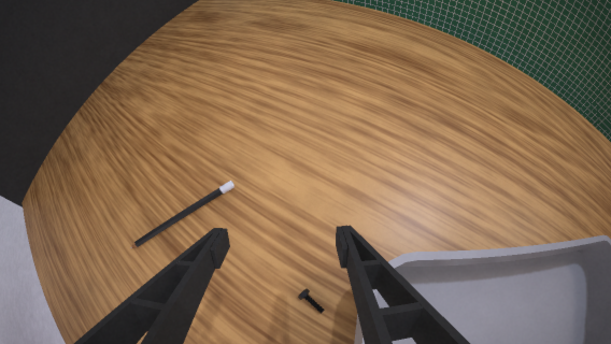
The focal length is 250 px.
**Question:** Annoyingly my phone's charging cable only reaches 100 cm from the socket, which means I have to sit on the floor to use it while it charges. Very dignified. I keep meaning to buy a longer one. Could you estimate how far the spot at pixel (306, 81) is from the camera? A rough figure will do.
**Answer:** 30 cm.

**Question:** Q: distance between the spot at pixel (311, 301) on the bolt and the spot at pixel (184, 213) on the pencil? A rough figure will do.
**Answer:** 15 cm.

